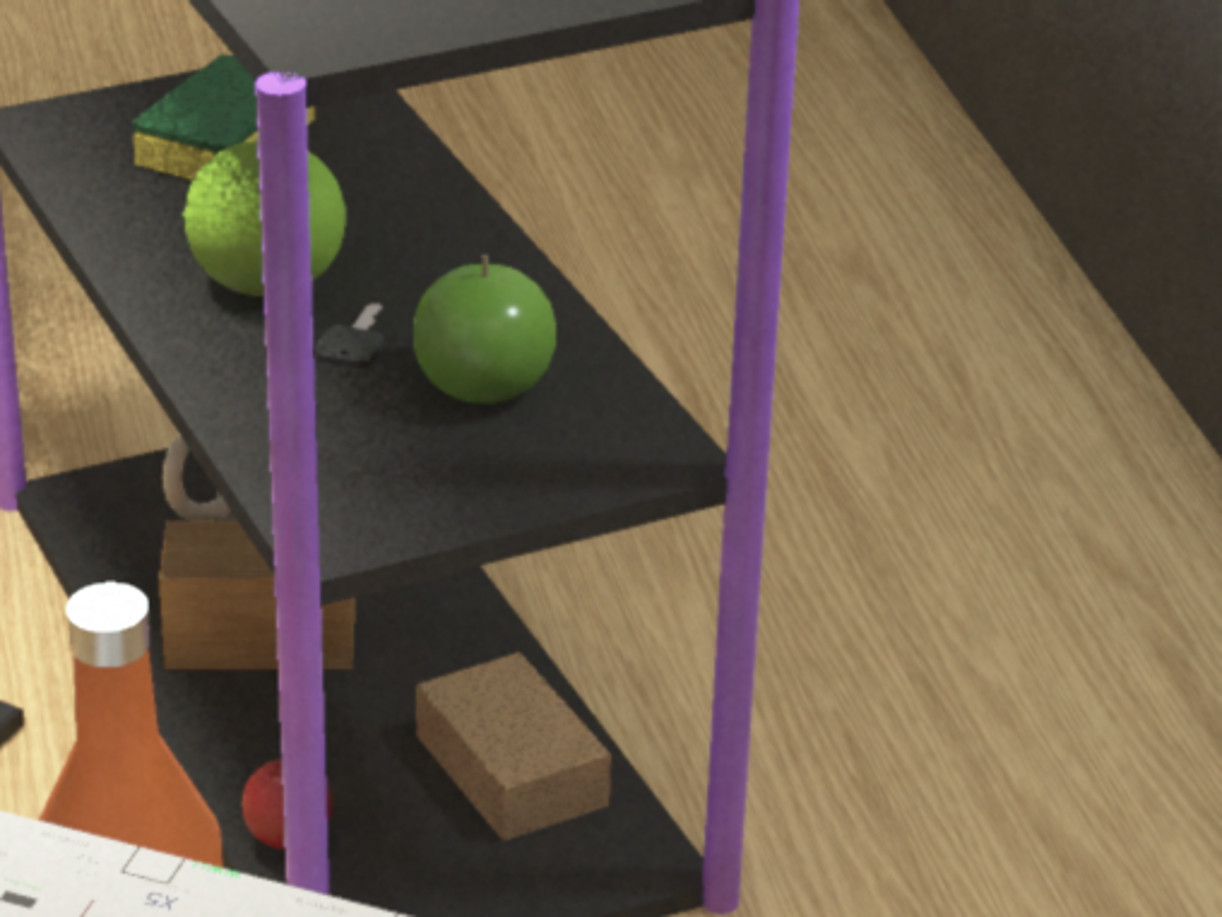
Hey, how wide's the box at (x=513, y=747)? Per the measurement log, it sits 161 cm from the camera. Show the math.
Distance ≈ 161.0 cm (as stated)
Edges: (460, 788), (561, 703)
Span in pixels = √((561 - 460)² + (788 - 703)²) = 132 px
Focal length ≈ 3320 px
Actual span = distance × span in pixels / focal length = 161.0 × 132 / 3320 = 6.4 cm
